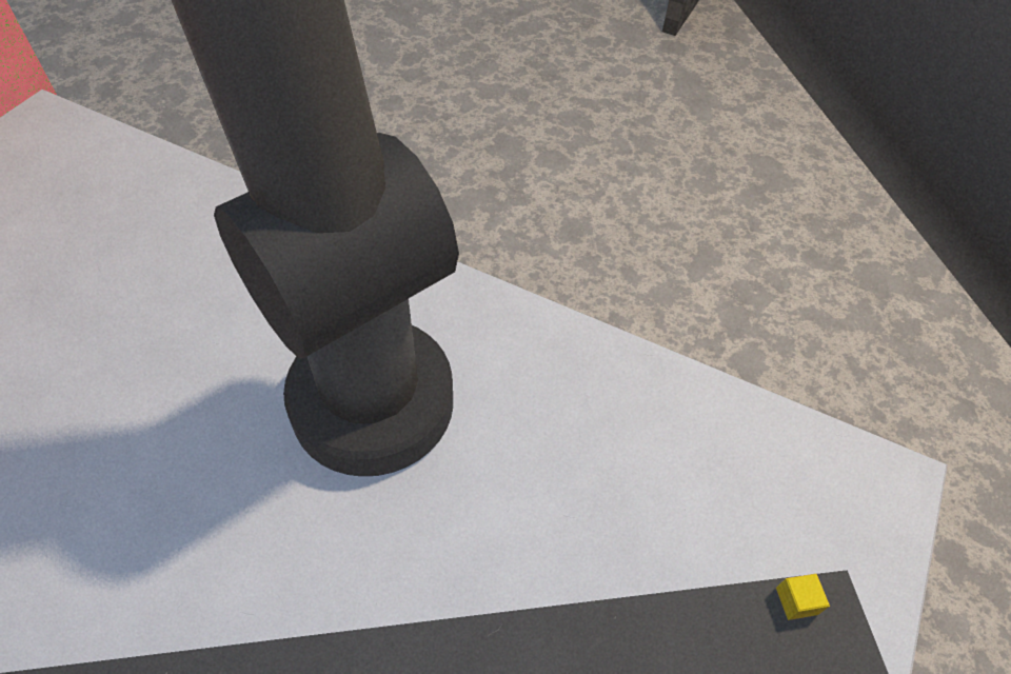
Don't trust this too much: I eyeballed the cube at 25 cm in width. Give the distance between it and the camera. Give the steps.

Physical size: about 2.7 cm
Endpoints: (782, 604), (822, 589)
Size in pixels = sqrt((822 - 782)^2 + (604 - 589)^2) = 43 px
Focal length: about 750 px
Depth = focal length * physical size / size in pixels = 750 * 2.7 / 43 = 47.1 cm
